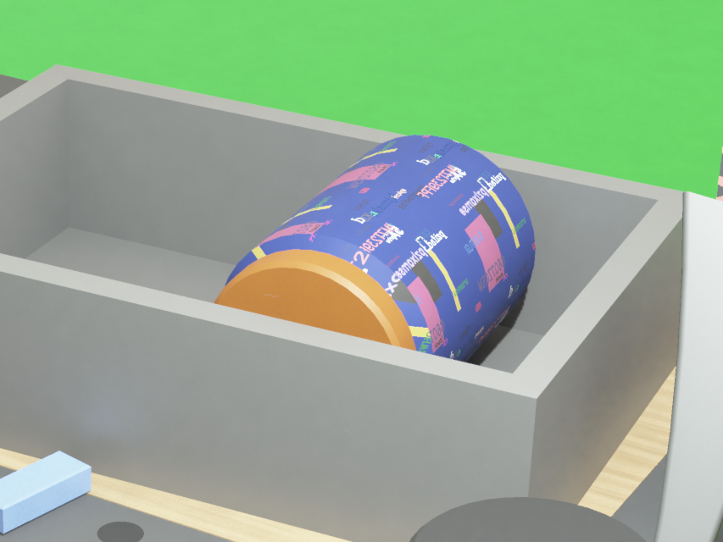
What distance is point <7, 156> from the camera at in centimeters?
104.8 cm
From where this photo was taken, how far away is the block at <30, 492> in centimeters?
88.3 cm
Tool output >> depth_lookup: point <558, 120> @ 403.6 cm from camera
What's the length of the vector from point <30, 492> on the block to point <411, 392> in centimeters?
15.9 cm
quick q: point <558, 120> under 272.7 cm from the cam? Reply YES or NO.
NO
